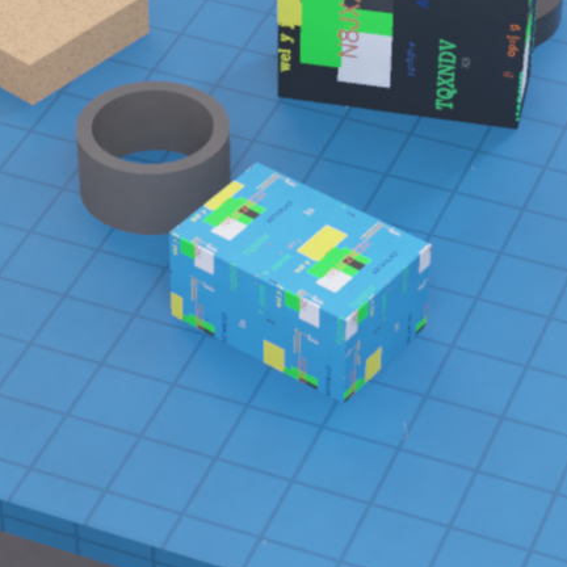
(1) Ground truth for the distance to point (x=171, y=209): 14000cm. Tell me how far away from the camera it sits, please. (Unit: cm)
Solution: Roughly 146cm. The 14000cm figure must have the wrong number or unit.
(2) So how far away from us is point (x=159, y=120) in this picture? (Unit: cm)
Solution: Approx. 152cm
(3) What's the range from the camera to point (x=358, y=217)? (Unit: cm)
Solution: Approx. 138cm
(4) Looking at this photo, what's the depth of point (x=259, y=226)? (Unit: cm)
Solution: Approx. 137cm
